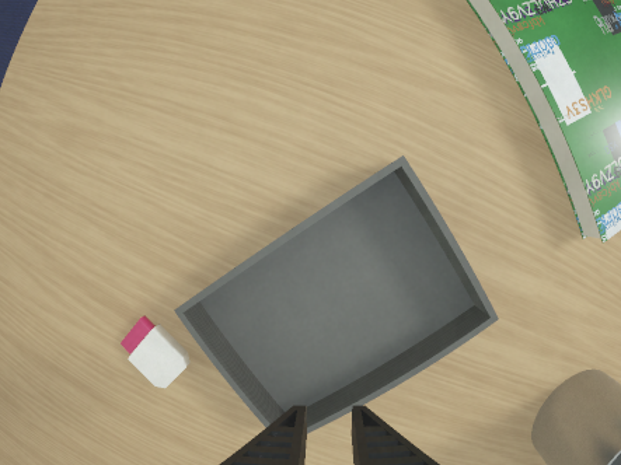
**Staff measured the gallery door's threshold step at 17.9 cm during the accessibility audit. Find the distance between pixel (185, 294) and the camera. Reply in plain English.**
Pixel (185, 294) sits 21.9 cm from the camera.

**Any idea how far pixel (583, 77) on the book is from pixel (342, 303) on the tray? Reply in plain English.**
Taking depth into account, pixel (583, 77) on the book and pixel (342, 303) on the tray are 21.2 cm apart.

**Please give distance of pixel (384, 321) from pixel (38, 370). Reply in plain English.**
Between pixel (384, 321) and pixel (38, 370), the distance is 29.4 cm.

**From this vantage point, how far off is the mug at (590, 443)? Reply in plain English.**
The camera sees the mug at (590, 443) at a depth of 14.7 cm.

